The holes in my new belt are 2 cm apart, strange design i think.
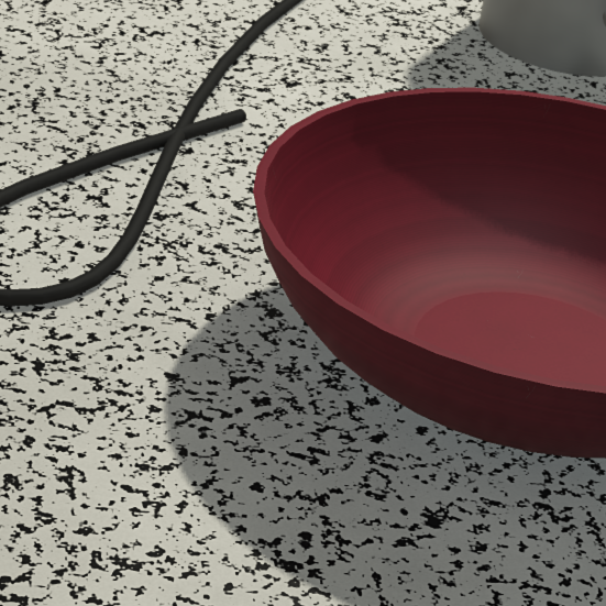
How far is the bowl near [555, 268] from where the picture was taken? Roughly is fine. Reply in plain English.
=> Seen from the camera, the bowl near [555, 268] lies at a depth of 58 cm.
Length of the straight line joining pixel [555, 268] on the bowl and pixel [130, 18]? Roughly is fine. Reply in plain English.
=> From pixel [555, 268] on the bowl to pixel [130, 18] it is 22 cm.
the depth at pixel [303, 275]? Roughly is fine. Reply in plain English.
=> The camera sees pixel [303, 275] at a depth of 47 cm.
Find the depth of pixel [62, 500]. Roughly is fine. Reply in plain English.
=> In camera coordinates, pixel [62, 500] has a depth of 46 cm.
